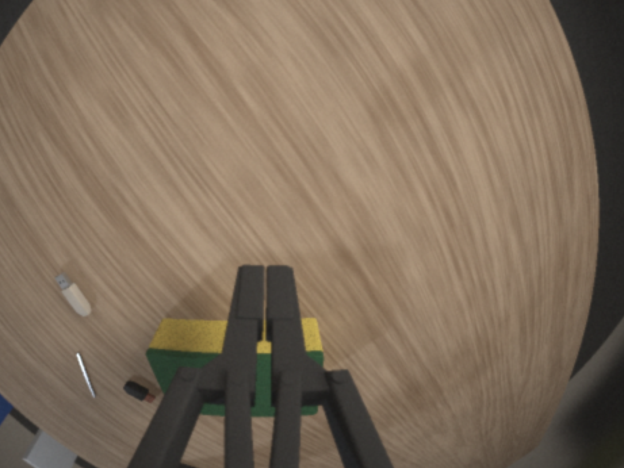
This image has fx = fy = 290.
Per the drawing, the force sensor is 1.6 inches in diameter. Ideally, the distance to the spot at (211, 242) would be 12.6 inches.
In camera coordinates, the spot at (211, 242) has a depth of 6.6 inches.
